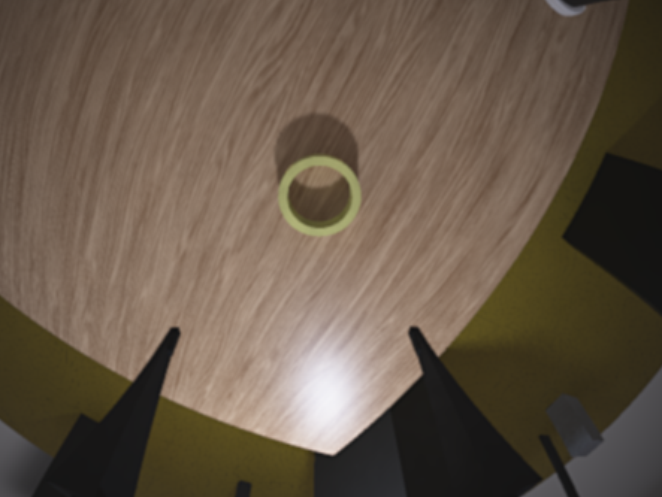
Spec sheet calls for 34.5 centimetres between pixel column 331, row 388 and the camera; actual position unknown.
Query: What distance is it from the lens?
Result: approx. 54 centimetres
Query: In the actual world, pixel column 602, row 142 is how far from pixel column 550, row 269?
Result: approx. 72.5 centimetres
